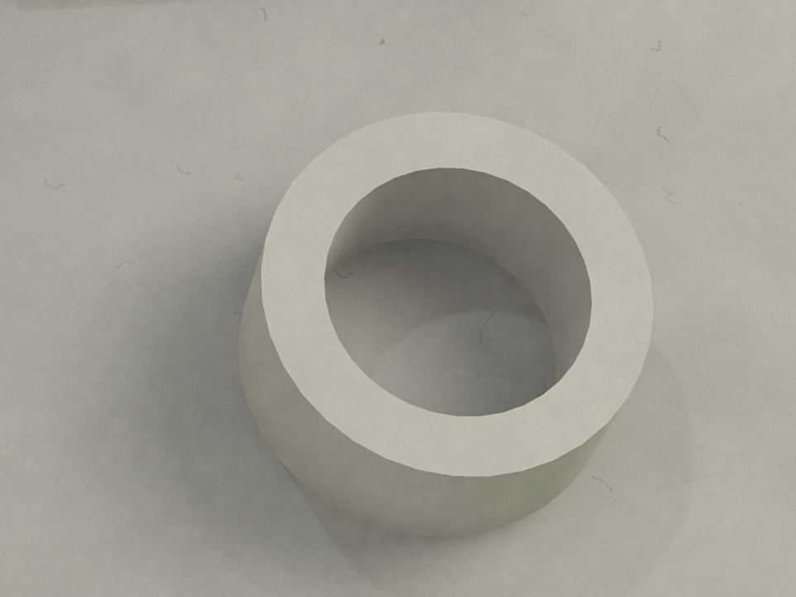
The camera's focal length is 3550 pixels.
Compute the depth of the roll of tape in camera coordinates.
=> About 1027 mm from the camera.
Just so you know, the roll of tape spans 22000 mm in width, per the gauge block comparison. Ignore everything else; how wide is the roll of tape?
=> It looks closer to 109 mm, so I'd double-check that 22000 mm.
